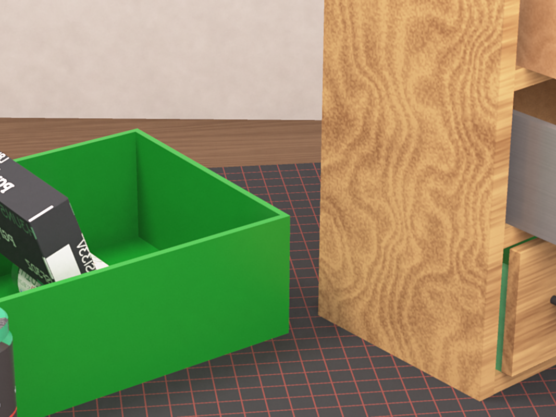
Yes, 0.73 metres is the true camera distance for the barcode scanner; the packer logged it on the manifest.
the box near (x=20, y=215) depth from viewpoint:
1.52 metres
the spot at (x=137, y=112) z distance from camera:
3.89 metres
